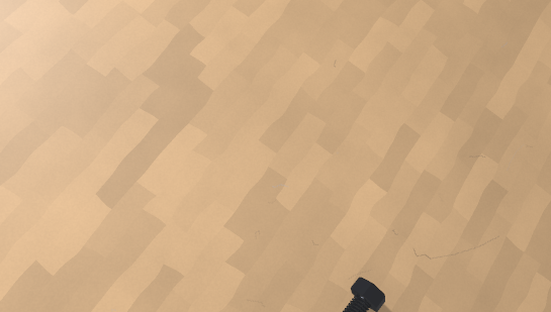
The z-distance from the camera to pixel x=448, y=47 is 0.21 m.
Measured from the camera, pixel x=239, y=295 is 0.16 m away.
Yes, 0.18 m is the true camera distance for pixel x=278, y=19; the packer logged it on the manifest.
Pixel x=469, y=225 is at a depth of 0.17 m.
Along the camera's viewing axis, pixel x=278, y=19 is 0.18 m out.
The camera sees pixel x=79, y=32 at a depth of 0.16 m.
